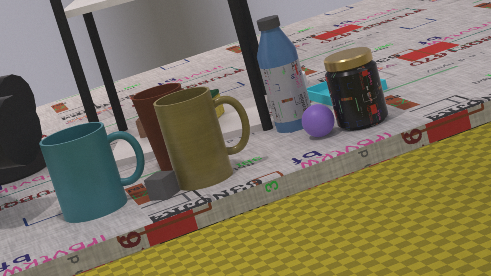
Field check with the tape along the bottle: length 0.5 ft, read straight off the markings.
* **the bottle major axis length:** 0.5 ft
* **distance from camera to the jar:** 4.2 ft
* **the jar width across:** 0.2 ft
